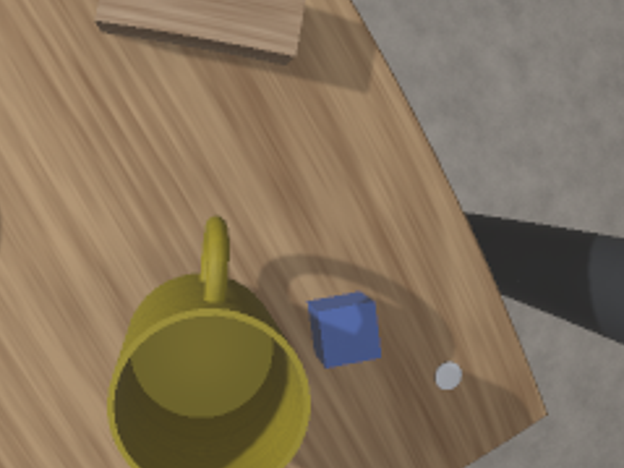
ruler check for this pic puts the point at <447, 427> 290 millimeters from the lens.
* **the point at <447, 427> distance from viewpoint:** 290 millimeters
